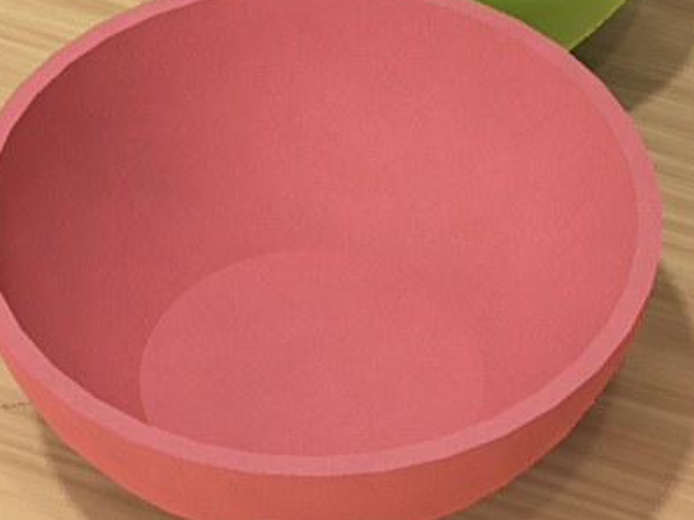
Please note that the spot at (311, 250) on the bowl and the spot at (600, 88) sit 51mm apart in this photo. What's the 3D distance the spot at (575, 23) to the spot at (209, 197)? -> 58mm
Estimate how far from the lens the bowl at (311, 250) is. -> 459mm
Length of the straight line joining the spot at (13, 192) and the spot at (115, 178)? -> 22mm
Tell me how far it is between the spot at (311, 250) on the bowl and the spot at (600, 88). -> 51mm
